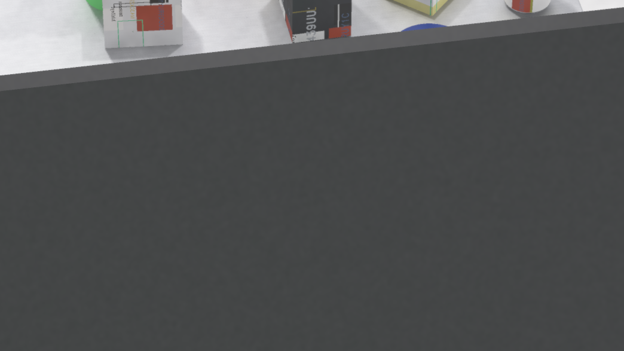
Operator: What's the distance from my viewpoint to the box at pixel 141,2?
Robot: That's 3.1 m.
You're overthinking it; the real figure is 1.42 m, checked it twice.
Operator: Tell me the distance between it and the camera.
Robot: 1.42 m.
